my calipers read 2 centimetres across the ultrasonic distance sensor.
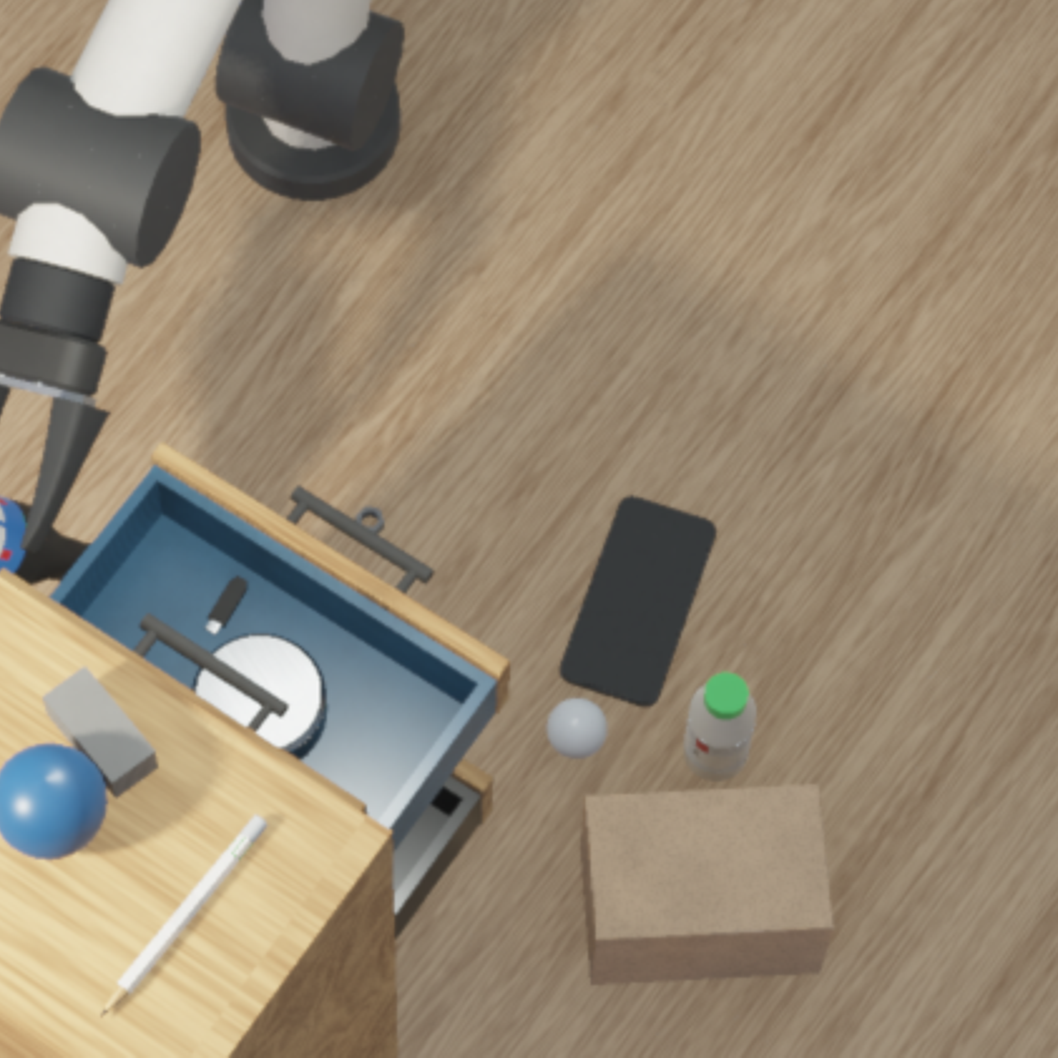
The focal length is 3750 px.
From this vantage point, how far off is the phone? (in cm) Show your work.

Physical size ≈ 7.4 cm
Opposite edges: (588, 583), (685, 617)
Apparent size = √((685 - 588)² + (617 - 583)²) = 103 px
Distance from the camera = focal length · physical size / apparent size = 3750 · 7.4 / 103 = 269.4 cm
